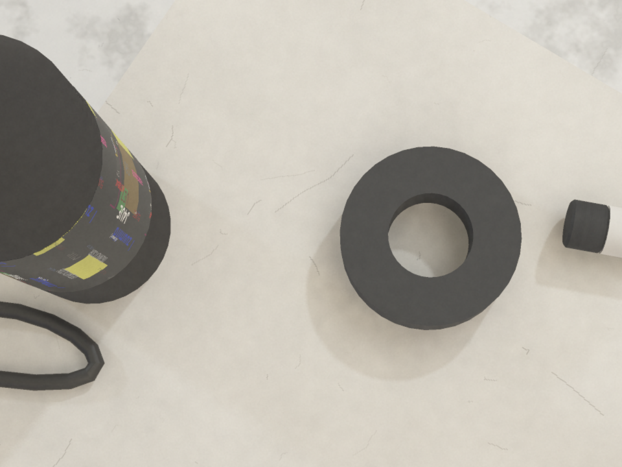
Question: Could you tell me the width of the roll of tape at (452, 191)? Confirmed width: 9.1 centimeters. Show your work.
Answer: True size = 9.1 cm (from the question)
There's nothing to calculate: the width is 9.1 cm.
